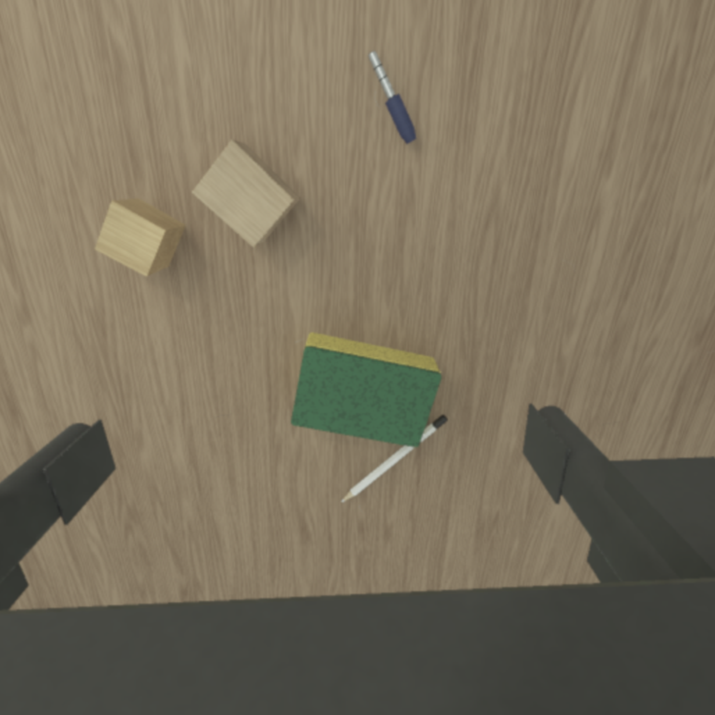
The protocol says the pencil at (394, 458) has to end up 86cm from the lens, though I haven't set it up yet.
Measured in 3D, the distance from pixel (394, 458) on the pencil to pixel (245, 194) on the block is 27cm.
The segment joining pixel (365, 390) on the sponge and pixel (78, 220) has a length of 26cm.
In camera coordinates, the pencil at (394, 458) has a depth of 40cm.
